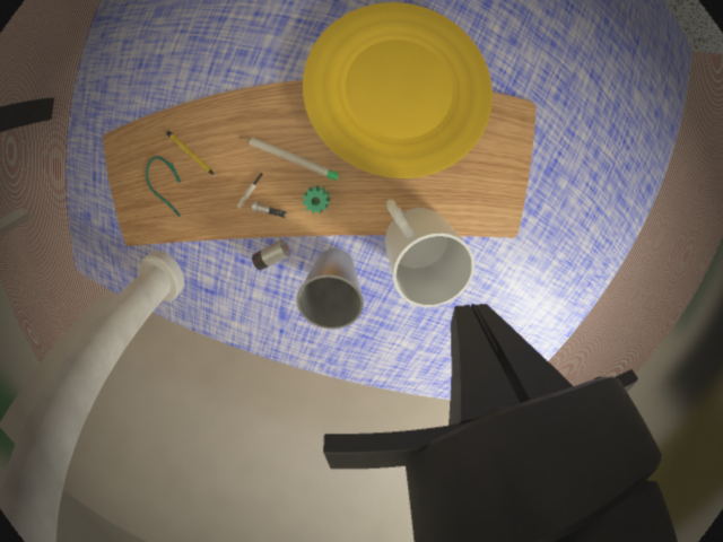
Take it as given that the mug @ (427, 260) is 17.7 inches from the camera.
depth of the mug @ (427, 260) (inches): 17.7
